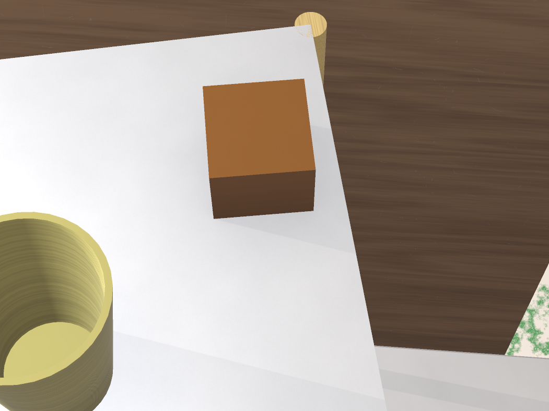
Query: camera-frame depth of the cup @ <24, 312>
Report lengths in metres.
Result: approx. 0.48 m
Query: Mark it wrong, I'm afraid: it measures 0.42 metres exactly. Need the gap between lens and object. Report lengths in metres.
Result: 0.42 m
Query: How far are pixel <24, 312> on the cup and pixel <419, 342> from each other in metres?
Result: approx. 1.073 m
